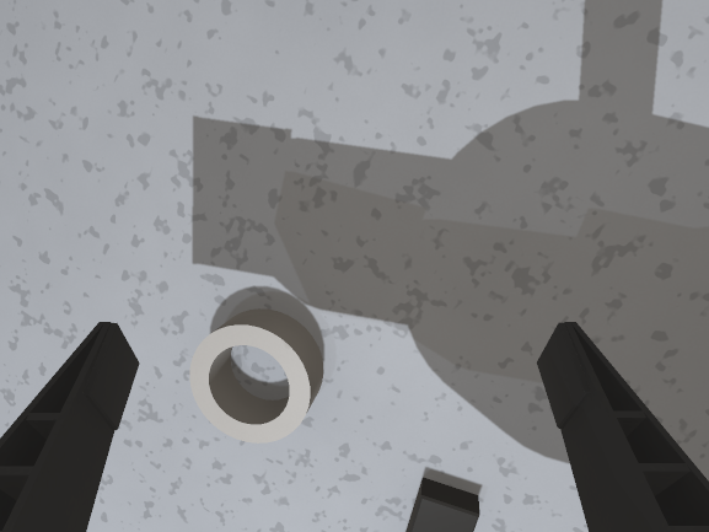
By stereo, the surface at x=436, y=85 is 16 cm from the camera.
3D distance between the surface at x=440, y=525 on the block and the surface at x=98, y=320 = 16.2 cm
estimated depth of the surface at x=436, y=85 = 16 cm
